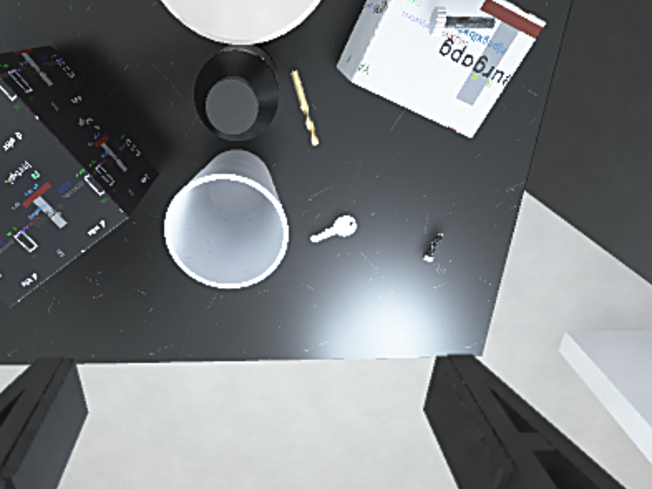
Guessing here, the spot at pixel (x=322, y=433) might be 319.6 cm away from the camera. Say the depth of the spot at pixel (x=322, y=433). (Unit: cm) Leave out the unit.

176.3

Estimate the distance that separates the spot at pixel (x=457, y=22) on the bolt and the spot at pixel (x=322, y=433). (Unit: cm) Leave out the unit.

171.4

